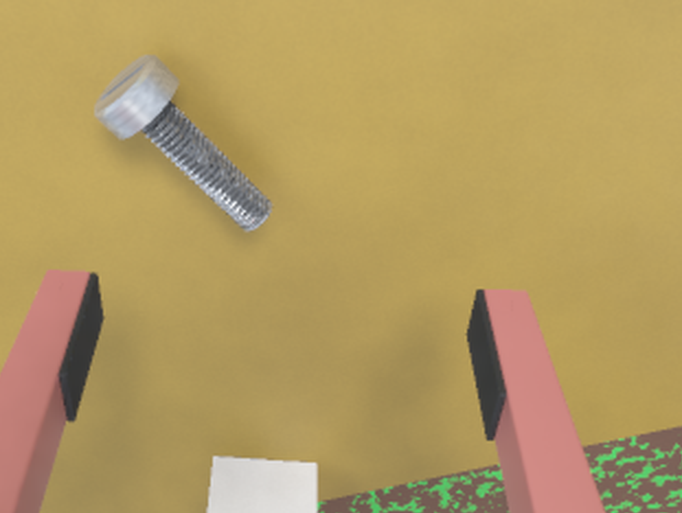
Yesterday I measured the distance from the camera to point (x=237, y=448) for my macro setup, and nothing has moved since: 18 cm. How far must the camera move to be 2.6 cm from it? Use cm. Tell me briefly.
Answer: It works out to 15.4 cm.
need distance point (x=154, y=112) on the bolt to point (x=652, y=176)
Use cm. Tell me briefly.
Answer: Straight line: 7.9 cm.
